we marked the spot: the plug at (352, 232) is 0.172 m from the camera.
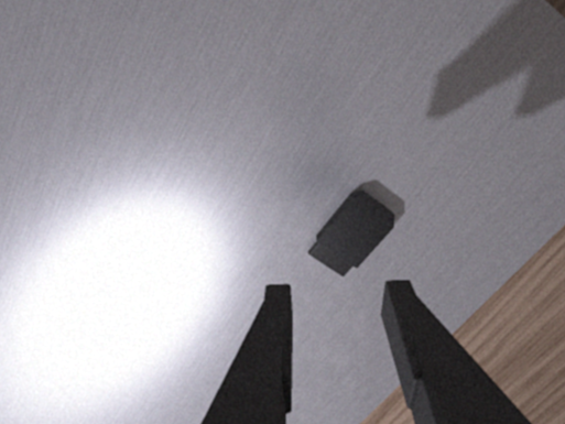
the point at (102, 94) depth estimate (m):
0.166
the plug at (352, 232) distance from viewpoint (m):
0.172
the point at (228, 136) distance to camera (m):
0.168
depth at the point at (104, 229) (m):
0.192
